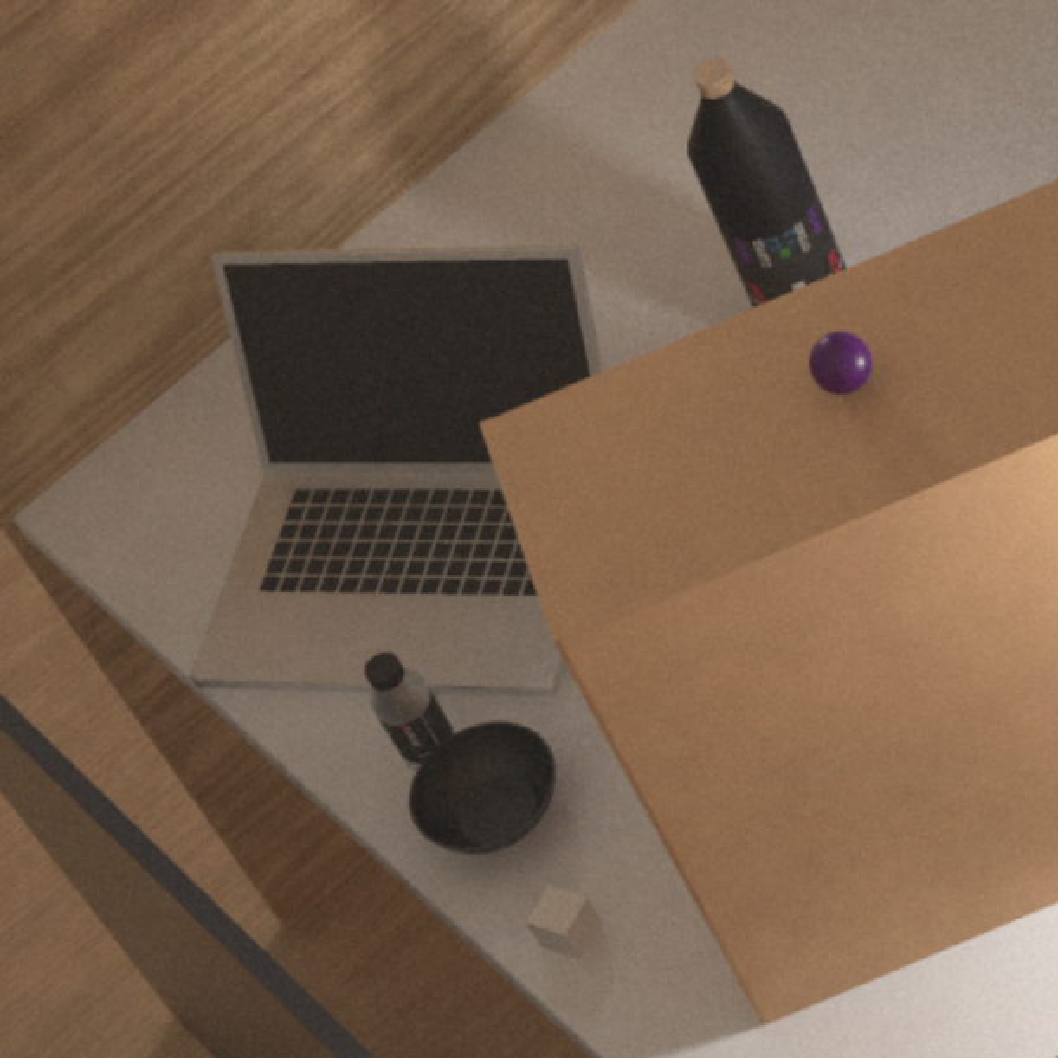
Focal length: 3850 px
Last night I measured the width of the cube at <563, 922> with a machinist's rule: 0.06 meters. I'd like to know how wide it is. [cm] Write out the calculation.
Actual size ≈ 6.0 cm (from the question)
Answer: 6.0 cm
